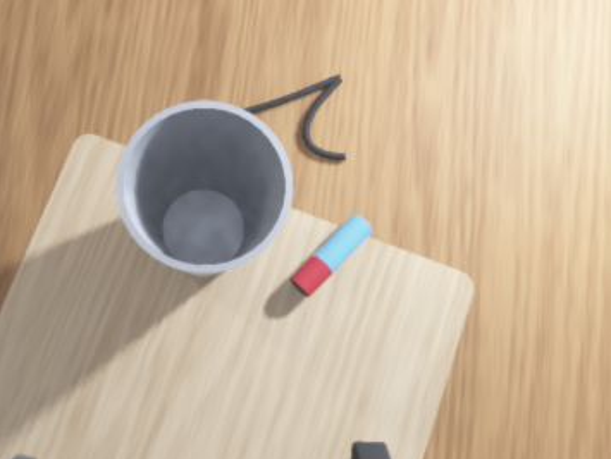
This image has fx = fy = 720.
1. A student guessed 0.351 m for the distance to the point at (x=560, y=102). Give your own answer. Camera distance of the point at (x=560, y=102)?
I'd say 0.432 m.
